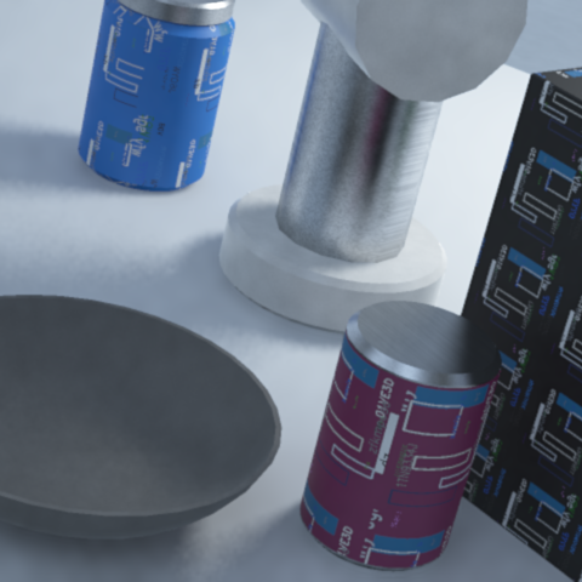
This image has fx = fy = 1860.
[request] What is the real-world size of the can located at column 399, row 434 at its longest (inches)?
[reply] 5 inches.
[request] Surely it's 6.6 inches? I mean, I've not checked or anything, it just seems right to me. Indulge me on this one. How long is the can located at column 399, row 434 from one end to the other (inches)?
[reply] 5 inches.
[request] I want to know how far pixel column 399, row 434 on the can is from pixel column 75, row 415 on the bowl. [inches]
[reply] 7.2 inches.
